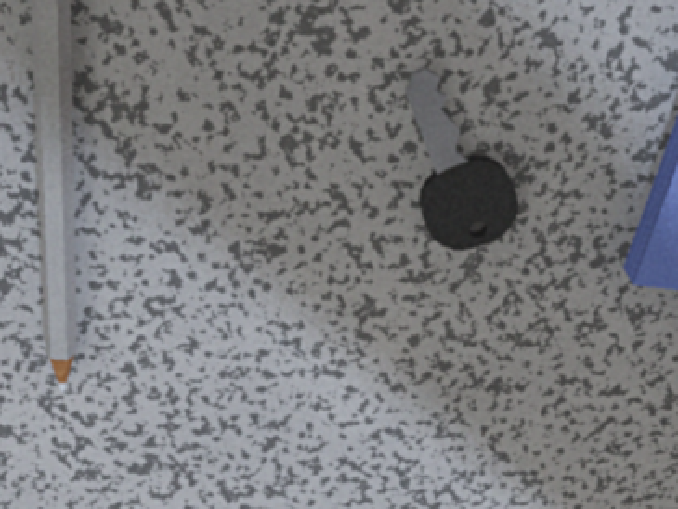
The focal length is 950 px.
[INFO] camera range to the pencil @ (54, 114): 19.4 centimeters
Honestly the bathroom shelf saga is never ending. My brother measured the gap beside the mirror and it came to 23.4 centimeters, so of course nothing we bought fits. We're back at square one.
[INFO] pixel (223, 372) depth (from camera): 23.7 centimeters
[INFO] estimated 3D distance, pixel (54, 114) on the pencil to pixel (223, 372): 7.7 centimeters
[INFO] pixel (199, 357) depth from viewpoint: 23.4 centimeters
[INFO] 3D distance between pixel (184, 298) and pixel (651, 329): 11.5 centimeters
